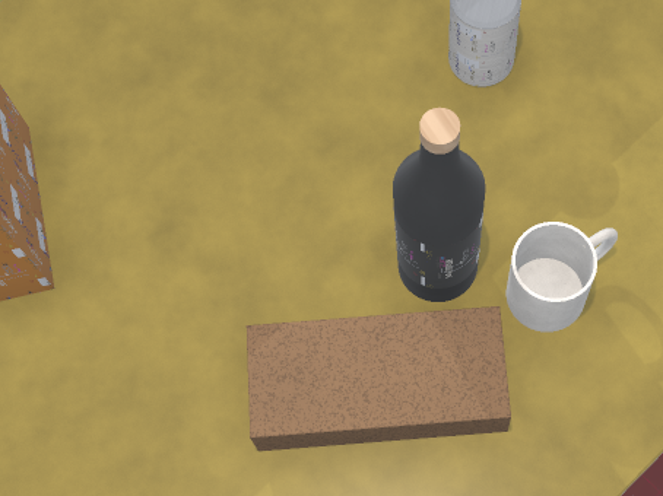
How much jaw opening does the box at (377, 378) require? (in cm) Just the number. 11
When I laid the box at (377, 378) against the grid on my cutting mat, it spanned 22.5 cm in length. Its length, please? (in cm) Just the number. 22.5
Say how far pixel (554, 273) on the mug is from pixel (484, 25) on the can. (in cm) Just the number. 24.1
